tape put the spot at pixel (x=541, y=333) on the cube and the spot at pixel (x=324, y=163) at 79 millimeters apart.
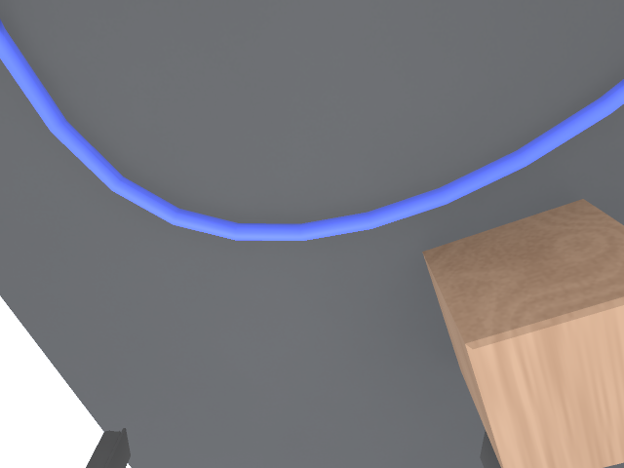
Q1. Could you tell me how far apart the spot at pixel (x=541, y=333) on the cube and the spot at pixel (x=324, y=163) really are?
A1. 79 millimeters

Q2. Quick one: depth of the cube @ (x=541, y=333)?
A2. 115 millimeters

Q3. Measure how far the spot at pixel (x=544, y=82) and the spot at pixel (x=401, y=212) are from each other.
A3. 57 millimeters

